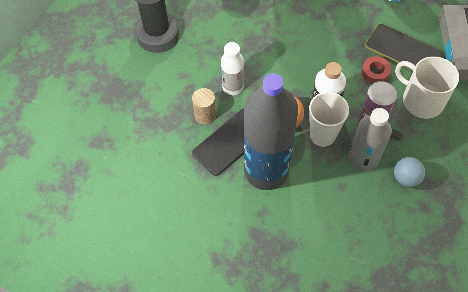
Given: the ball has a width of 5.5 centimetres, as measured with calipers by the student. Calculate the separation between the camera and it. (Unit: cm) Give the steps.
Physical size ≈ 5.5 cm (your figure)
Edge pixels: (394, 171), (425, 171)
Apparent size = 425 - 394 = 31 px
Focal length ≈ 610 px
Depth = focal length × physical size / apparent size = 610 × 5.5 / 31 = 108.2 cm
